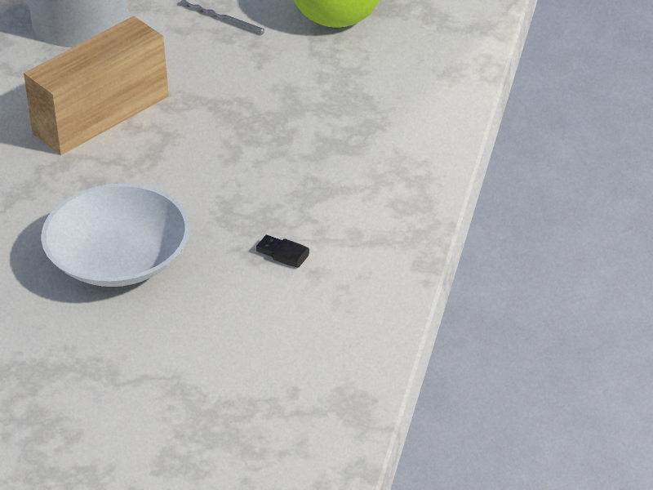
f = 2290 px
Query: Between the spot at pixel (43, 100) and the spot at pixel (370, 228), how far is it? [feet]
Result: 0.7
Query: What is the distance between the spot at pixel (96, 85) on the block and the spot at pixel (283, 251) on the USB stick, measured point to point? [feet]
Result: 0.6
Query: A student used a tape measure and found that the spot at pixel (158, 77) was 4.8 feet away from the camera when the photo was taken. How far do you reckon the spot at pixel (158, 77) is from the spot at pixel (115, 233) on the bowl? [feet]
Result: 0.4
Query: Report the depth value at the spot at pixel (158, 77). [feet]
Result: 4.8
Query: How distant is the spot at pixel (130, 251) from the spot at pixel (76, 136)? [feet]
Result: 0.4
